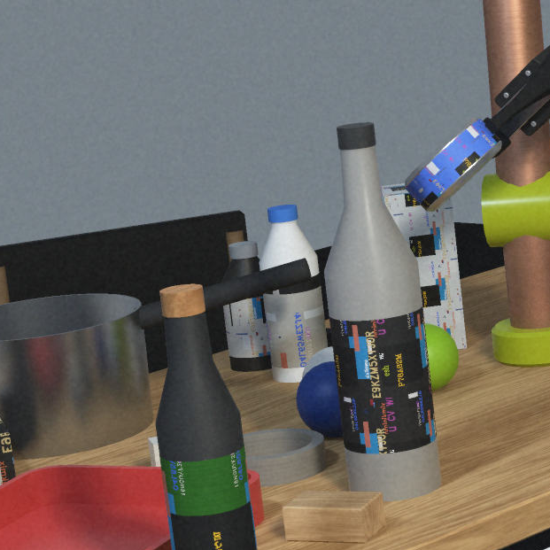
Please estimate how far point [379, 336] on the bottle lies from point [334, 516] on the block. 0.16 m.
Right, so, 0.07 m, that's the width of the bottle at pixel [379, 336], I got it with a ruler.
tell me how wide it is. 0.07 m.
